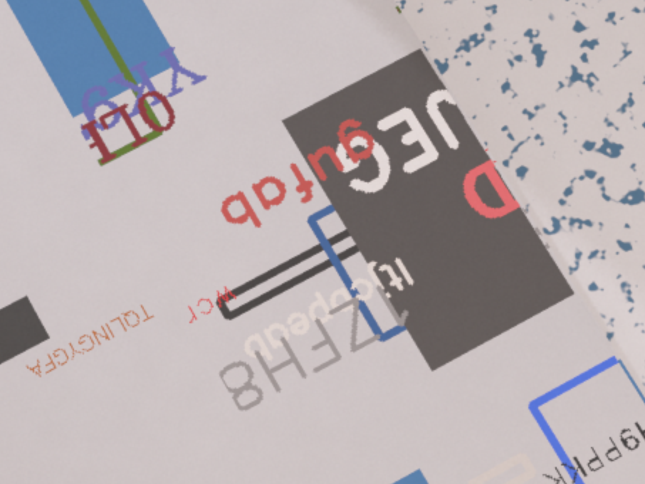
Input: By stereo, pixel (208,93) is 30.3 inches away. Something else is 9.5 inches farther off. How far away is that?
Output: 39.8 inches.
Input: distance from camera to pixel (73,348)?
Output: Roughly 29.2 inches.
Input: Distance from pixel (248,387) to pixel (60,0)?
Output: Roughly 5.6 inches.
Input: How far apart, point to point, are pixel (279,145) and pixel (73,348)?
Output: Roughly 3.5 inches.
